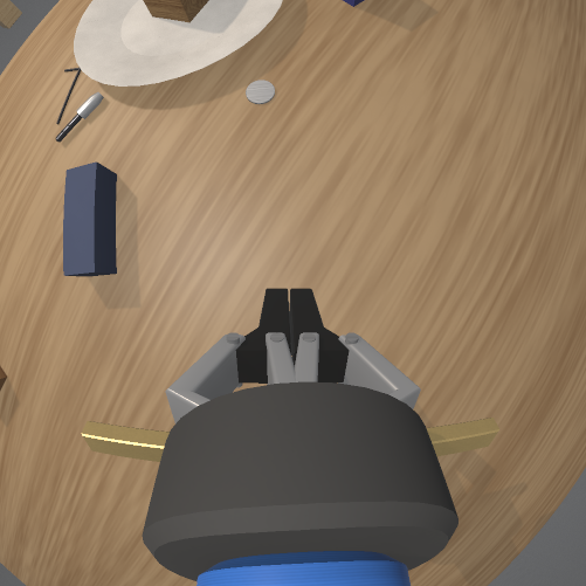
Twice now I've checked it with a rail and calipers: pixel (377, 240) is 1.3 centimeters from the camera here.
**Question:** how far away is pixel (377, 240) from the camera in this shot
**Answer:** It looks closer to 21.7 centimeters, so I'd double-check that 1.3 centimeters.

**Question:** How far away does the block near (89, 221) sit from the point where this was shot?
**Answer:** I'd say 19.1 centimeters.

